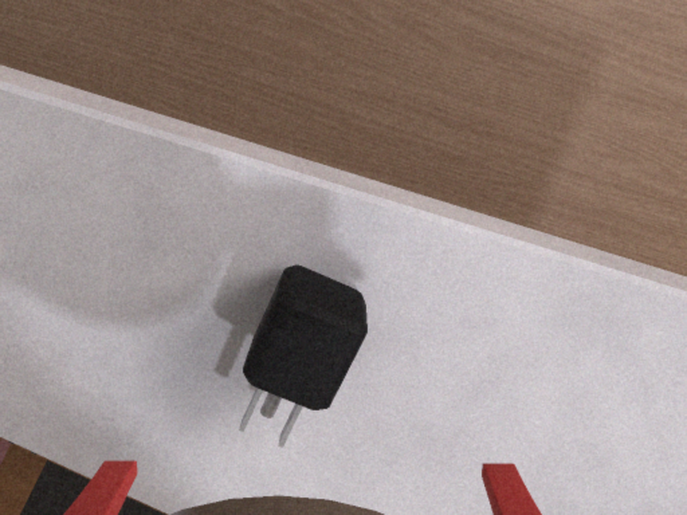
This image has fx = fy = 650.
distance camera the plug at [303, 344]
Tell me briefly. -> The camera is 0.176 m from the plug at [303, 344].
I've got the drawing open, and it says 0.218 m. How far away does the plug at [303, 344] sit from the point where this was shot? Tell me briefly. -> 0.218 m, as you mentioned.
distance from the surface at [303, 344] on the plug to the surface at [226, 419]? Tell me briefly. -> I get 0.075 m.
